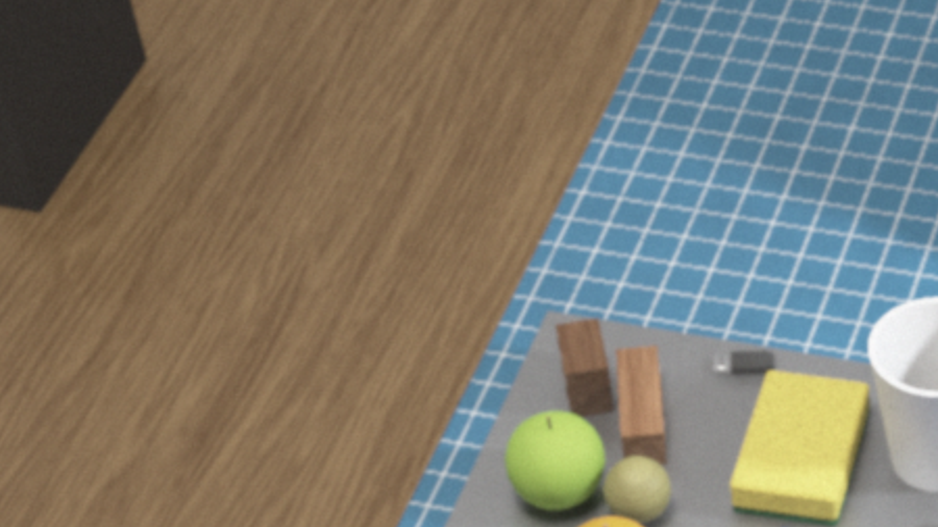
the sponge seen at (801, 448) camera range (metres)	1.73
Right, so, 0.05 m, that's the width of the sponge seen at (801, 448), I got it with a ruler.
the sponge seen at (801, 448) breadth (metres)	0.05
